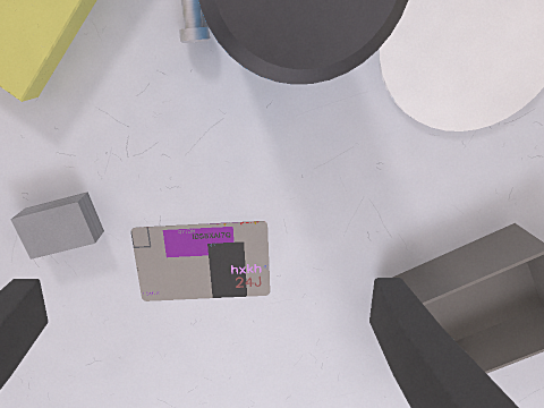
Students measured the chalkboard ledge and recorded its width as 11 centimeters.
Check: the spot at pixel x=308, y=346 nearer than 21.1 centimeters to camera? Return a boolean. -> false
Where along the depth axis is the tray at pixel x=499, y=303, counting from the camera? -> 29.6 centimeters
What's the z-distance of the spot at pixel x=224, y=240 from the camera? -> 27 centimeters
